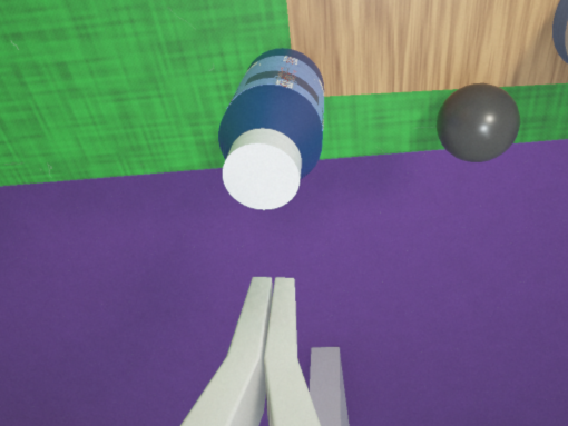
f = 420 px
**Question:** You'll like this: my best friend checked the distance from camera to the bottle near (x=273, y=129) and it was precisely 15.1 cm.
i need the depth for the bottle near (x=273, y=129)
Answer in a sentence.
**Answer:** No need to estimate: it's 15.1 cm.

